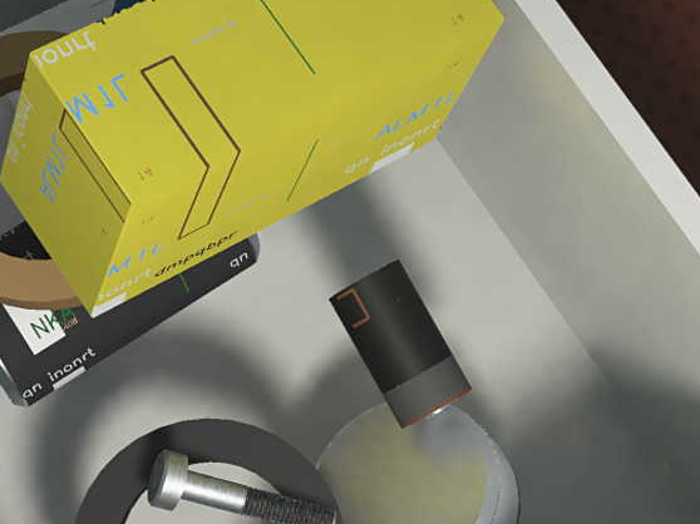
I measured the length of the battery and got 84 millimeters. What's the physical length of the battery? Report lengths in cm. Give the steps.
Real span ≈ 8.4 cm (given)
There's nothing to calculate: the length is 8.4 cm.
